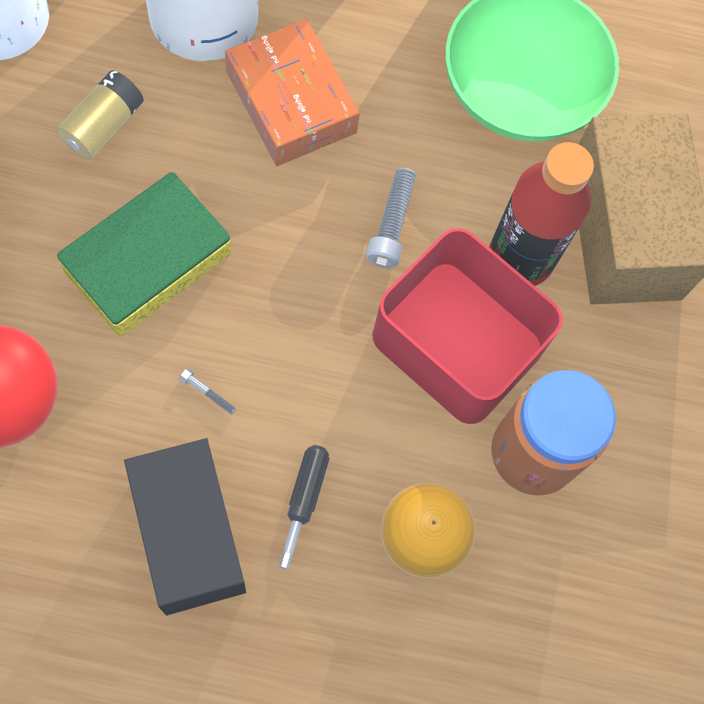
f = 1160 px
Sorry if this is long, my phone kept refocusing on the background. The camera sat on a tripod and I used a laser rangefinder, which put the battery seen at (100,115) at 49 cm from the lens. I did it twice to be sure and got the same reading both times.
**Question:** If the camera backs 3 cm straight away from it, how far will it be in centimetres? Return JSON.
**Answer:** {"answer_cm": 52}

